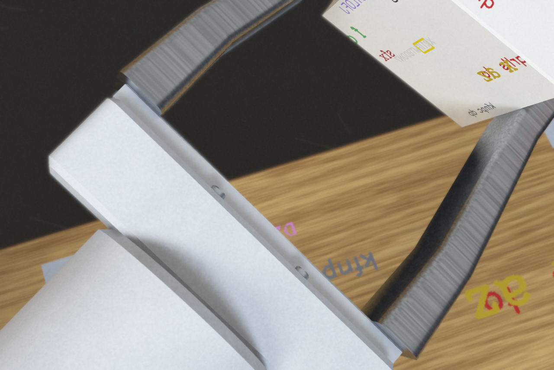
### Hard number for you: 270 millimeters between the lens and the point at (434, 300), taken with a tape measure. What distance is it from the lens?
The z-distance from the camera to the point at (434, 300) is 270 millimeters.

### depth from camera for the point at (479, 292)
The camera is separated from the point at (479, 292) by 503 millimeters.

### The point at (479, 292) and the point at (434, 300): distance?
The vector from the point at (479, 292) to the point at (434, 300) has a length of 243 millimeters.

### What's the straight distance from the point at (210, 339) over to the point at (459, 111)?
The direct distance between the point at (210, 339) and the point at (459, 111) works out to 137 millimeters.

